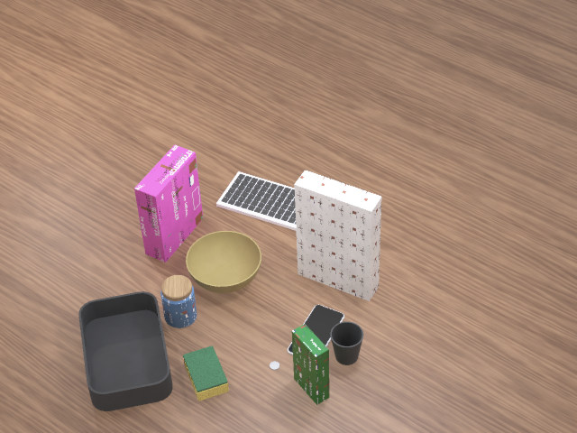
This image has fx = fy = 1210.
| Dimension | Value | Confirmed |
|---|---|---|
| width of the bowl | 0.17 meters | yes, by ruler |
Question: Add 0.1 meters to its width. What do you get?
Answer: 0.27 meters

